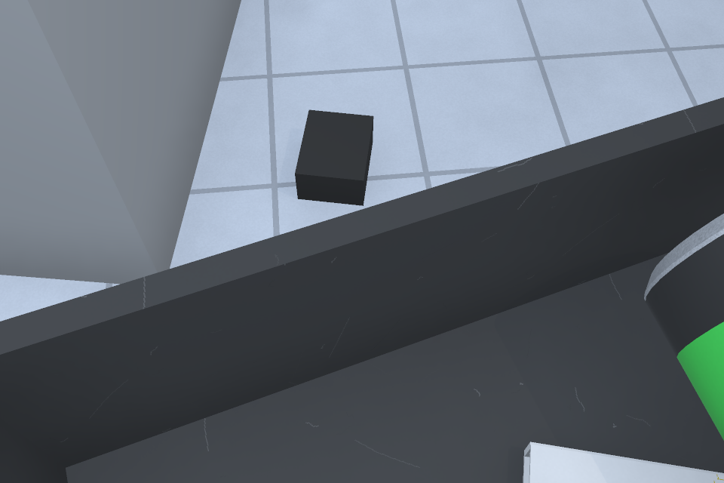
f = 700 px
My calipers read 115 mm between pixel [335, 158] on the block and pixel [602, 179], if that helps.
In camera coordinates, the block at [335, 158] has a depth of 285 mm.
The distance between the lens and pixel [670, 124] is 205 mm.
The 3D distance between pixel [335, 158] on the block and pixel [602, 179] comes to 115 mm.
